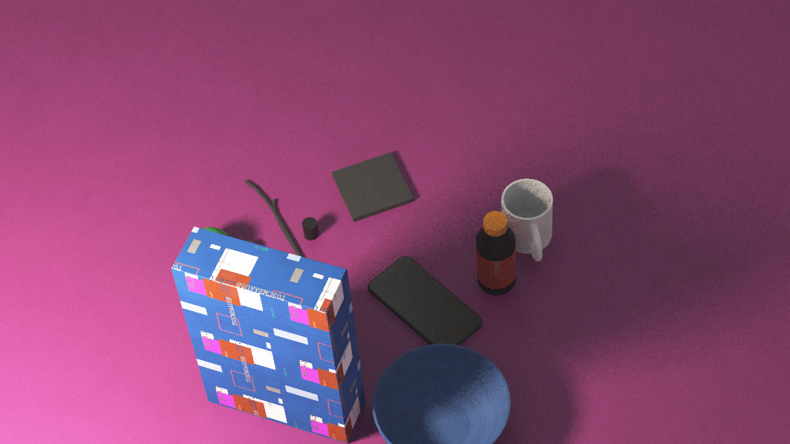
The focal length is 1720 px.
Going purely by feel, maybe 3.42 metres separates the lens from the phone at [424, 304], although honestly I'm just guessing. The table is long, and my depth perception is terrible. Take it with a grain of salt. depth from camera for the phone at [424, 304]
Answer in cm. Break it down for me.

Real size ≈ 7.3 cm
Edges: (407, 325), (442, 284)
Size in the image = √((442 − 407)² + (325 − 284)²) = 54 px
Depth = focal length × real size / size in the image = 1720 × 7.3 / 54 = 232.5 cm
